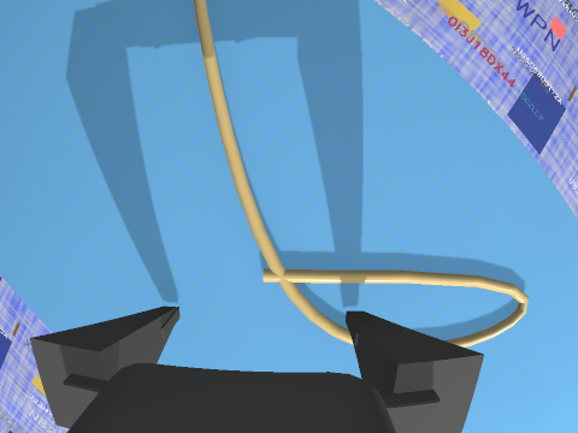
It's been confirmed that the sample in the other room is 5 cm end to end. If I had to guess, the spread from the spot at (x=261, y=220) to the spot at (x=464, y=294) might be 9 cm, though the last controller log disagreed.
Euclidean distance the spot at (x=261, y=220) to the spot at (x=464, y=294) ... 11 cm
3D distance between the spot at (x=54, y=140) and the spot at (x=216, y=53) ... 9 cm
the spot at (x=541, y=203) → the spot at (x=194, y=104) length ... 18 cm
